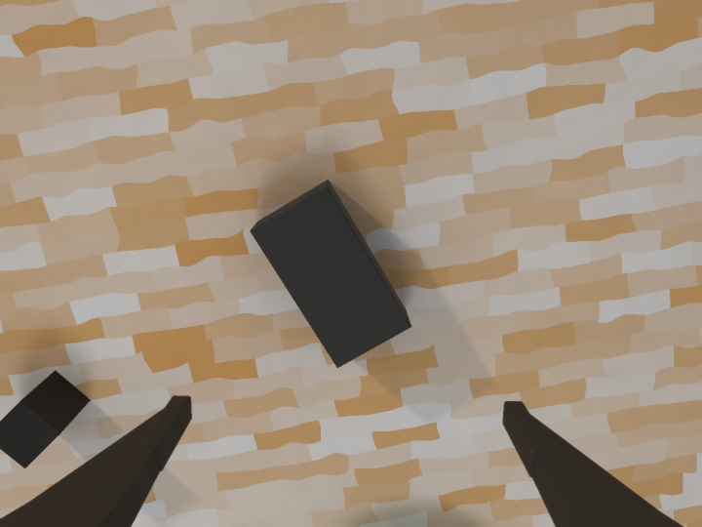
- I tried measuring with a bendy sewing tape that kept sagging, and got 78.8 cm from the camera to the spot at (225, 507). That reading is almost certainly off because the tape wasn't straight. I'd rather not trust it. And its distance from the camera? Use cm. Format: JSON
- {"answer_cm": 34.7}
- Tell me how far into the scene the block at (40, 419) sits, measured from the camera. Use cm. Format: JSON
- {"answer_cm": 29.3}
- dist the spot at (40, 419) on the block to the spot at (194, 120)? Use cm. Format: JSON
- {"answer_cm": 16.3}
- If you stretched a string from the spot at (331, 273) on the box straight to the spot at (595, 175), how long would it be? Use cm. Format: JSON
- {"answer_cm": 14.3}
